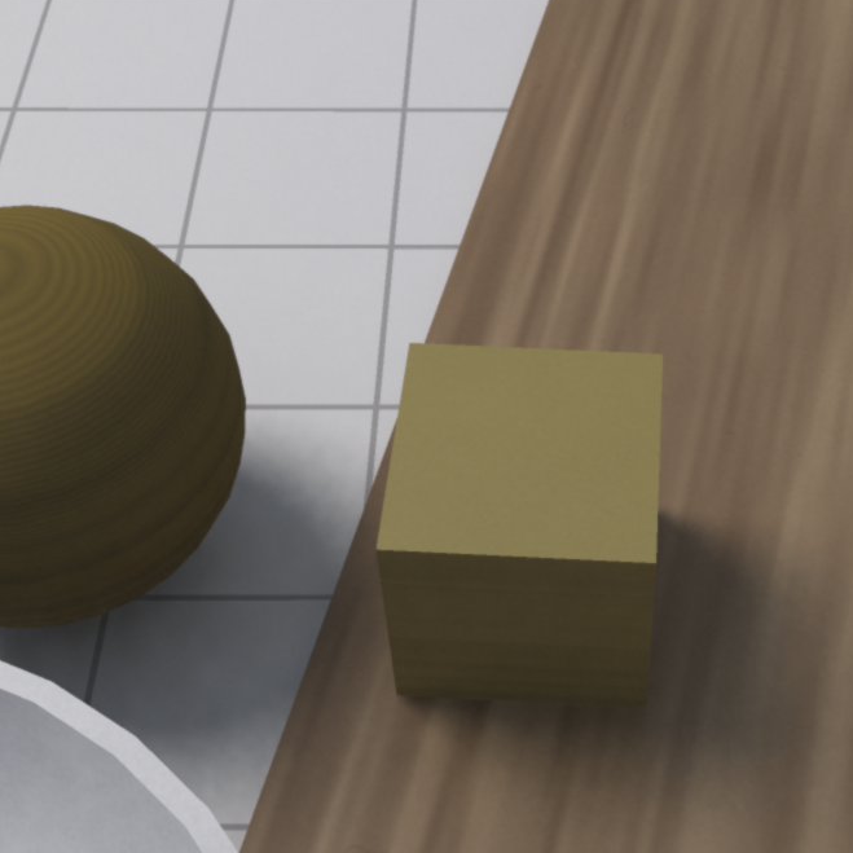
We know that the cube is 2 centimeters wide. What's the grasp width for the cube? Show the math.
True size = 2.0 cm, as given
There's nothing to calculate: the width is 2.0 cm.
